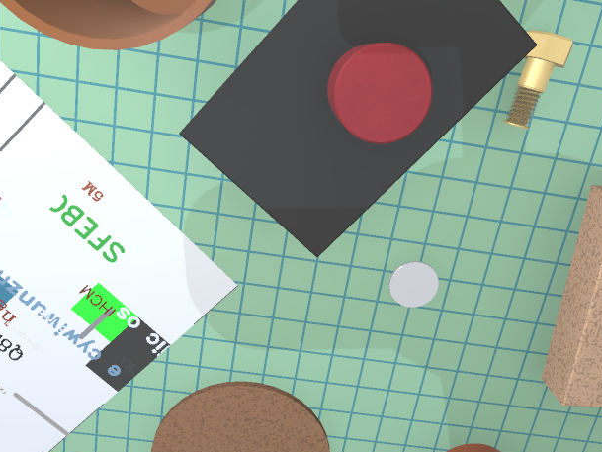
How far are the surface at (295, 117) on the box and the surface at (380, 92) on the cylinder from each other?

about 38 mm

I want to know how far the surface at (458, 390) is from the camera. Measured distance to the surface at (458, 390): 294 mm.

294 mm

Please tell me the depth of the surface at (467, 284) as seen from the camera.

about 274 mm

